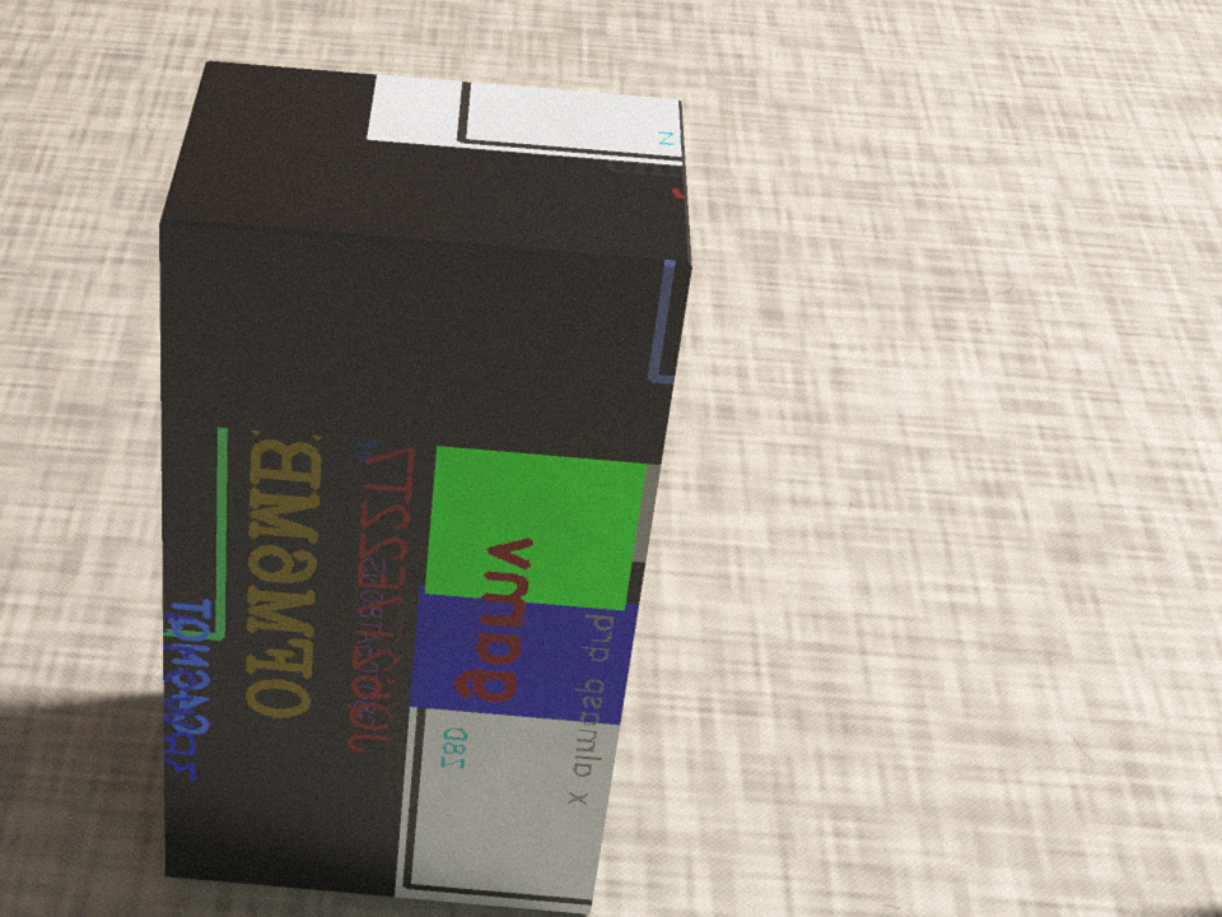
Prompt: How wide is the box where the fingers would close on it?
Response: about 3.6 in

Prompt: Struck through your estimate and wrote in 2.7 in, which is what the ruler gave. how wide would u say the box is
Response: 2.7 in

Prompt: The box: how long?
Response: about 5.2 in

